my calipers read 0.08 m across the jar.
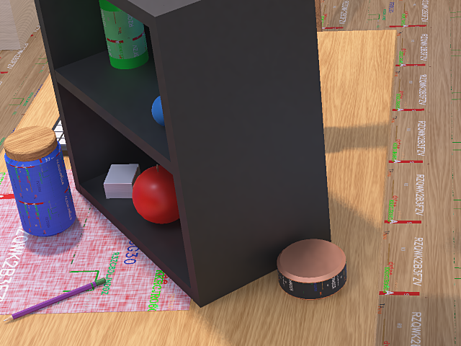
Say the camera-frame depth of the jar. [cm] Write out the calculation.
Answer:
Physical span = 8.0 cm (given)
Opposite edges: (12, 187), (66, 175)
Apparent span = √((66 - 12)² + (187 - 175)²) = 55 px
Focal length ≈ 1080 px
Distance from the camera = focal length · physical span / apparent span = 1080 · 8.0 / 55 = 157.1 cm
